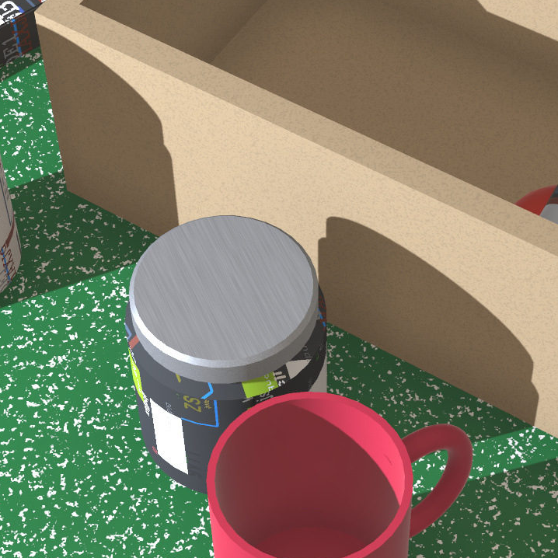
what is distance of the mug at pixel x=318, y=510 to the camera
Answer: 743 millimeters
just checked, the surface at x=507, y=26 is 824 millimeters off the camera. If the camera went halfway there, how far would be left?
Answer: 412 millimeters
